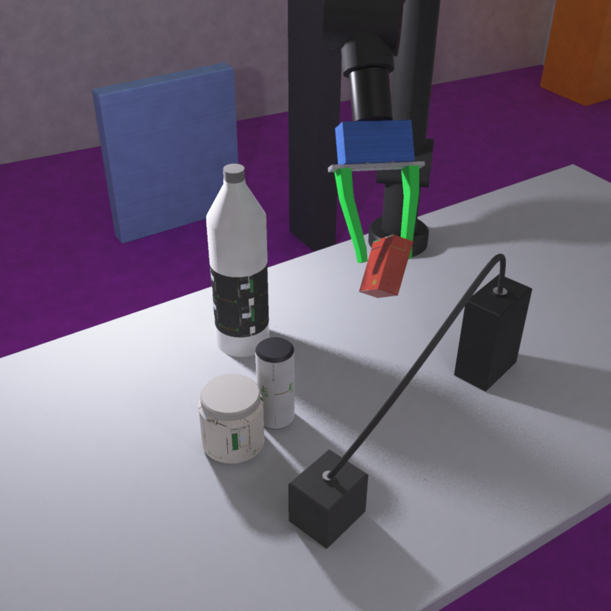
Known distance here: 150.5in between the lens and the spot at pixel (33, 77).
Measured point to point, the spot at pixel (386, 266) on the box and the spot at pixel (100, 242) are 95.7in apart.
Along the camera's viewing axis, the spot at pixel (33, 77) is 150.5in out.
